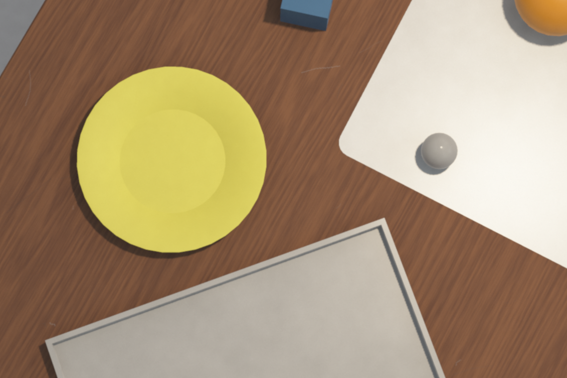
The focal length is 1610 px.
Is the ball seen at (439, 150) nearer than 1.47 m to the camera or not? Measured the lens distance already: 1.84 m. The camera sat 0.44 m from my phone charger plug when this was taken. No.
